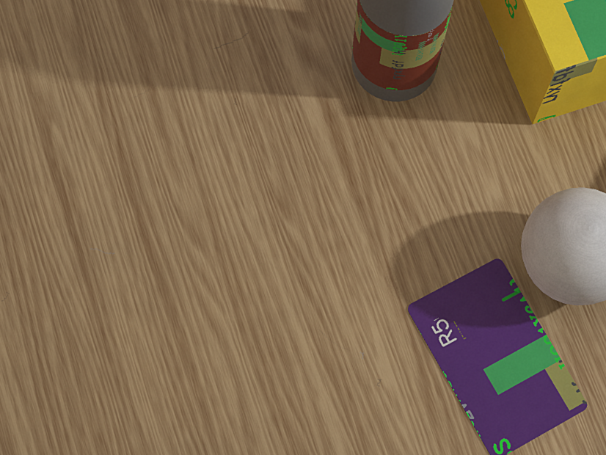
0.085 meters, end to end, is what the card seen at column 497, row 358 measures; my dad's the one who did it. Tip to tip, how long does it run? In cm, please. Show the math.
True span ≈ 8.5 cm, as given
No estimate is needed, so the answer is 8.5 cm.
